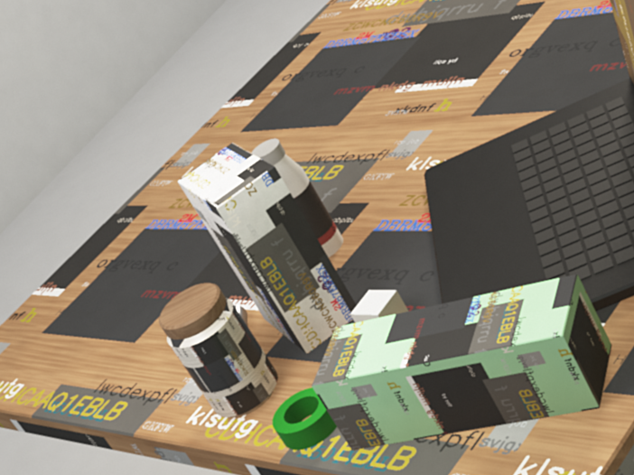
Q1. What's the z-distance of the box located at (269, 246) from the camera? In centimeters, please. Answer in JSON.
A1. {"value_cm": 122}

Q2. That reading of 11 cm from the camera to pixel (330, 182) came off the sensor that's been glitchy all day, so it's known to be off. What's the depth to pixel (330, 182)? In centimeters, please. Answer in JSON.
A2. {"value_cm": 152}

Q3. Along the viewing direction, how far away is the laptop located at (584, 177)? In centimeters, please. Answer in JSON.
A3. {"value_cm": 126}

